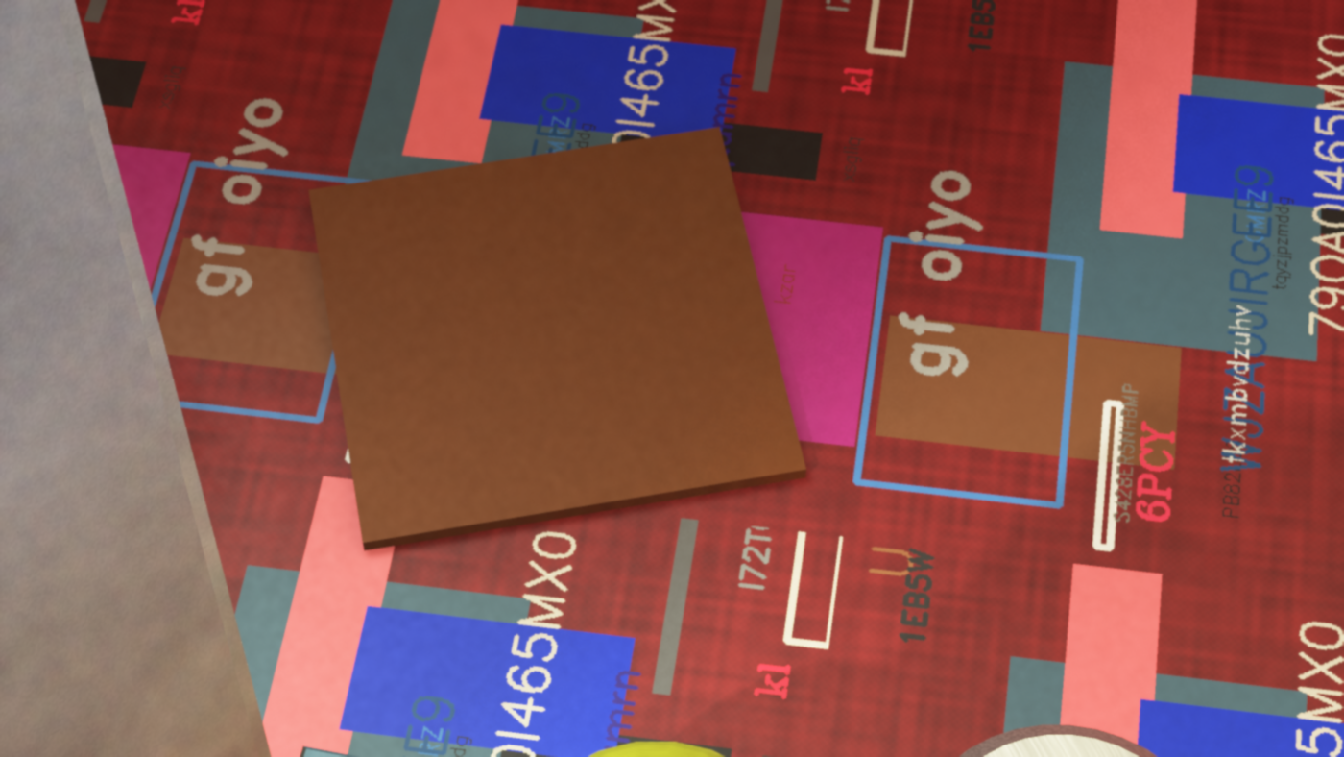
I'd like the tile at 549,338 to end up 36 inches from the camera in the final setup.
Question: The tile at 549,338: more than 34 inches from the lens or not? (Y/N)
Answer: N.

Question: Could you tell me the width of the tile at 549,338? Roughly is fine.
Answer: 4 inches.

